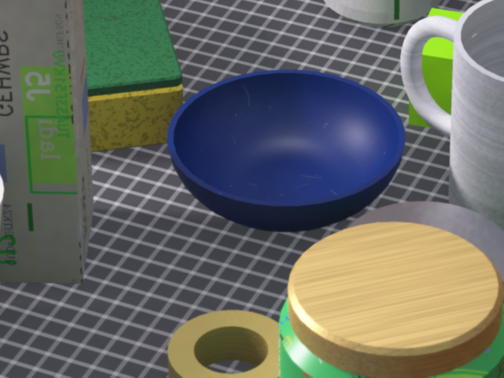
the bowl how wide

11 cm

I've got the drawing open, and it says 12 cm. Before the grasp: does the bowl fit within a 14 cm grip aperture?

yes

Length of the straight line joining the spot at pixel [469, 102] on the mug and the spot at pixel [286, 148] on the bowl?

13 cm

